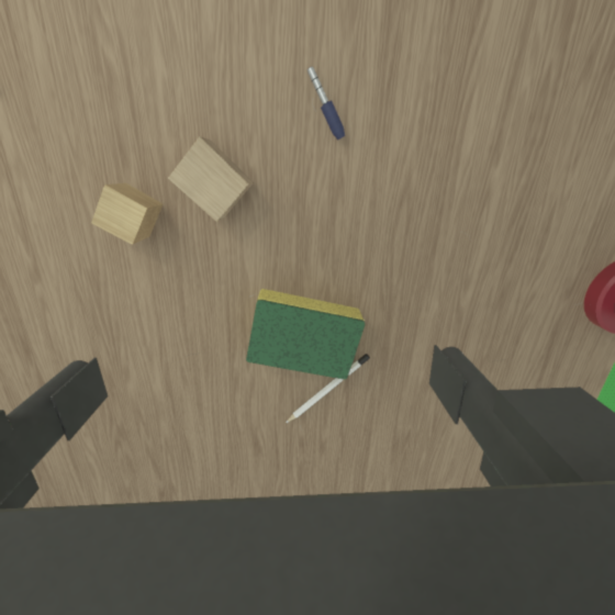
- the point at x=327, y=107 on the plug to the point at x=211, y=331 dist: 10.1 in.
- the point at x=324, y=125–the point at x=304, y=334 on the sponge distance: 7.9 in.
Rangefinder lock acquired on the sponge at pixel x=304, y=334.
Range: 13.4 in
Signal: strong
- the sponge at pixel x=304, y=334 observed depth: 13.4 in.
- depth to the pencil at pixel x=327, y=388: 15.9 in.
